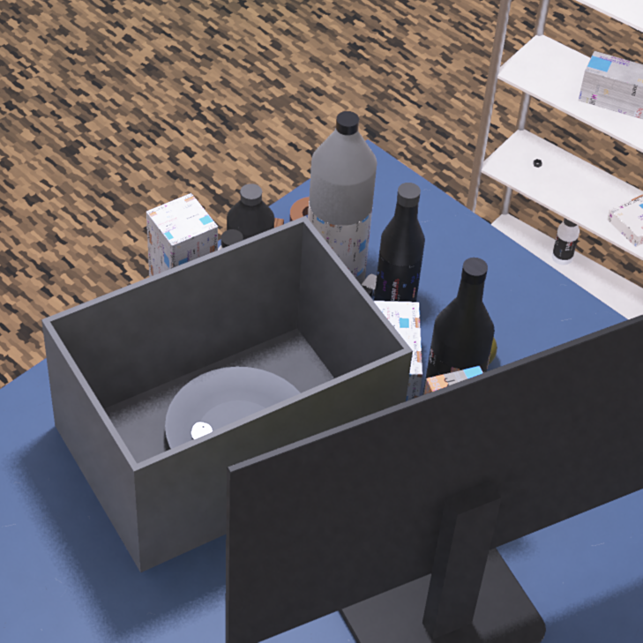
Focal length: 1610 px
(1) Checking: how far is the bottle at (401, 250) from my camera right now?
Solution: 218 centimeters
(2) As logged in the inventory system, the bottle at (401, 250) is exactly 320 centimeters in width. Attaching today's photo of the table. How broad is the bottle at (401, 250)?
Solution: It looks closer to 6 centimeters, so I'd double-check that 320 centimeters.
